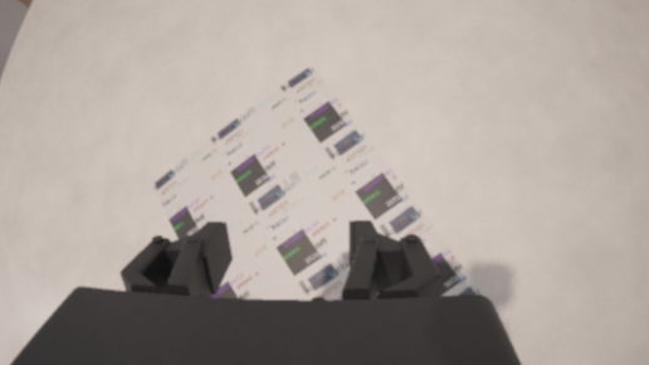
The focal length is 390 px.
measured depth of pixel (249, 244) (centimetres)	35.5
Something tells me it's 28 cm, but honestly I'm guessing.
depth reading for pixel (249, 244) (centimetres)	35.5
